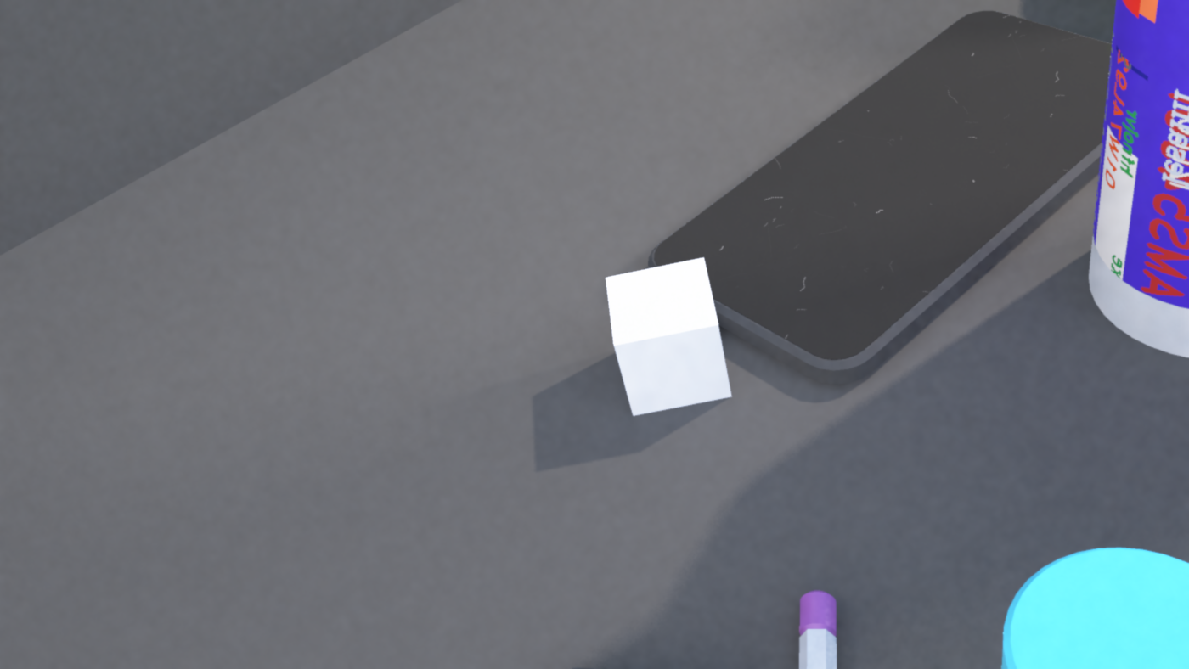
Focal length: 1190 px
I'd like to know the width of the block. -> I'd put it at 0.025 meters.
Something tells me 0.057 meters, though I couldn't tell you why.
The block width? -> Just about 0.025 meters.
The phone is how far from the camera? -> It's about 0.325 meters away.
